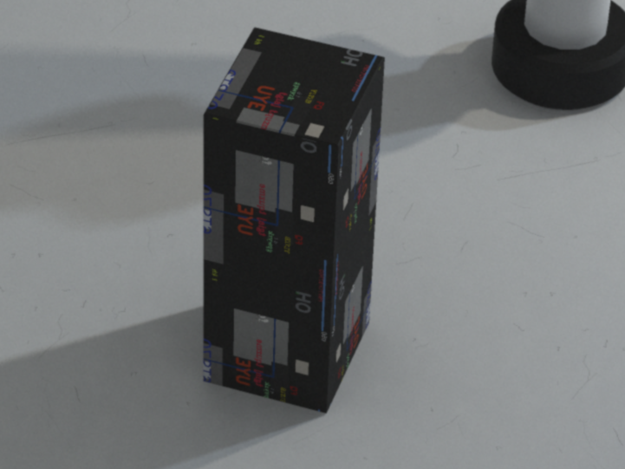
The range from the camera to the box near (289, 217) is 1.35 m.
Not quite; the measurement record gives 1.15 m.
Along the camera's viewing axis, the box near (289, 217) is 1.15 m out.
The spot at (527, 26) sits 1.38 m from the camera.
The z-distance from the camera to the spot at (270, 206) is 1.15 m.
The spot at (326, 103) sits 1.13 m from the camera.
